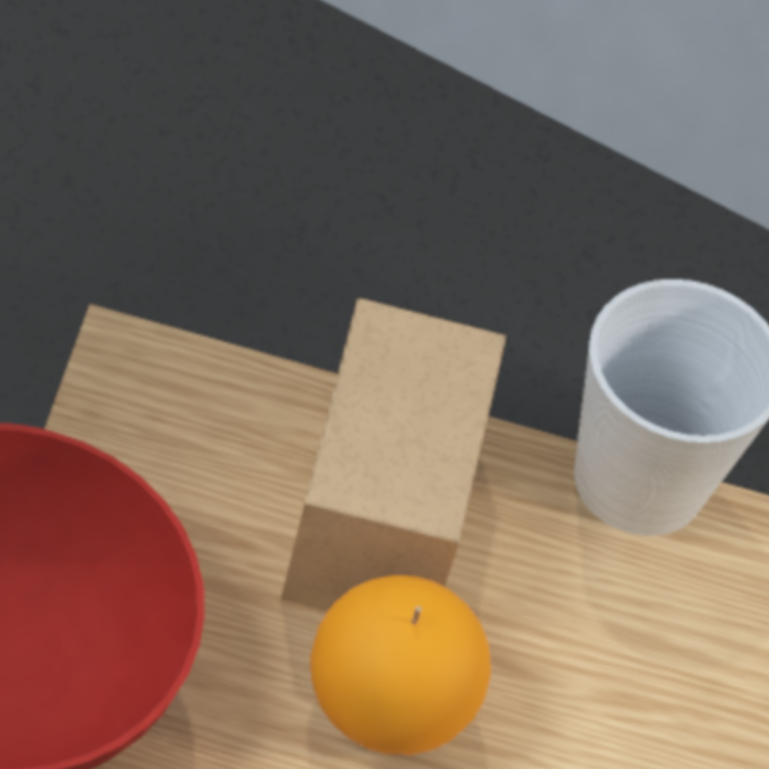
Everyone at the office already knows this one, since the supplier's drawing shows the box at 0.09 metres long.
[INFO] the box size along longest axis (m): 0.09
